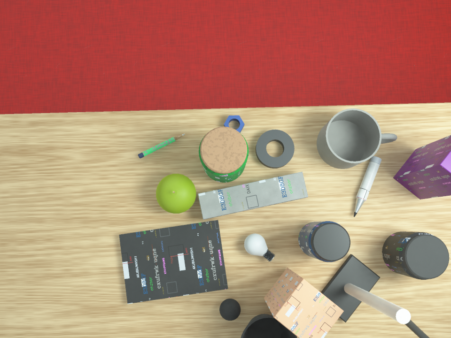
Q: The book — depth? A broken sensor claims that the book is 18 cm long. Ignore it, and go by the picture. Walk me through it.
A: Real size ~ 17.5 cm
Endpoints: (123, 269), (222, 254)
Size in the image = sqrt((222 - 123)**2 + (269 - 254)**2) = 100 px
Focal length ~ 490 px
Depth = focal length * real size / size in the image = 490 * 17.5 / 100 = 85.8 cm
